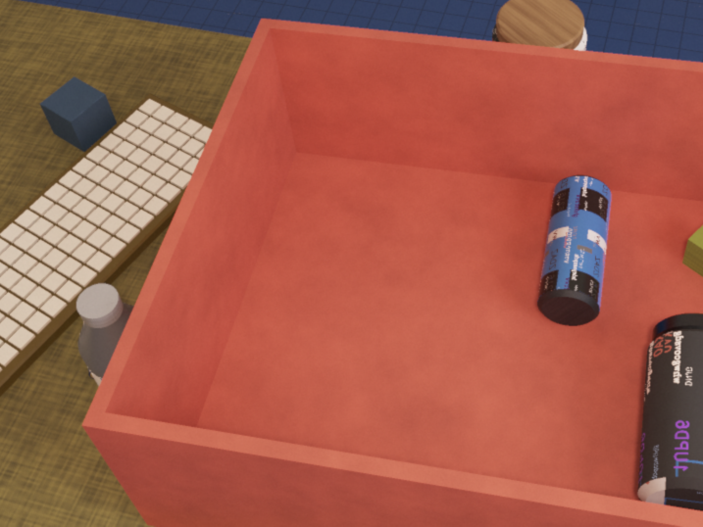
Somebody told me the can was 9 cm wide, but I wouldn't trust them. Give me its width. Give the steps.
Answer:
Distance from the camera: about 89.4 cm
Edges: (545, 246), (605, 254)
Size in pixels = sqrt((605 - 545)^2 + (254 - 246)^2) = 61 px
Focal length: about 1030 px
Physical size = distance from the camera * size in pixels / focal length = 89.4 * 61 / 1030 = 5.3 cm
